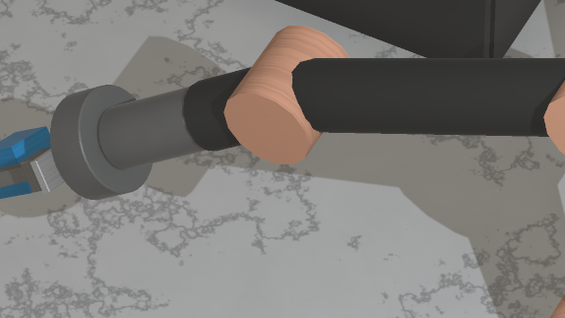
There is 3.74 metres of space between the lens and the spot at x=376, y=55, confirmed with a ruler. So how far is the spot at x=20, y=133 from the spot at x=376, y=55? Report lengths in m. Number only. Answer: 0.4
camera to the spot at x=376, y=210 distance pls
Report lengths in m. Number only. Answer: 3.61
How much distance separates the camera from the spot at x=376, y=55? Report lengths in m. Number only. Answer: 3.74
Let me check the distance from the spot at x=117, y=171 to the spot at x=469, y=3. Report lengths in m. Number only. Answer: 0.42
